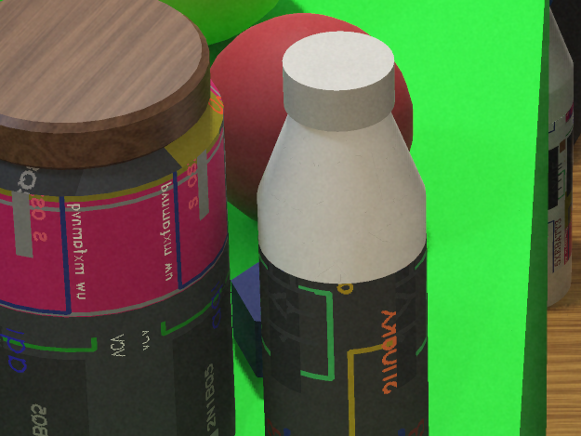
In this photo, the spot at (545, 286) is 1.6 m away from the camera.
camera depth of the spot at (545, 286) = 1.6 m
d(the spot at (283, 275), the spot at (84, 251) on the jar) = 0.05 m
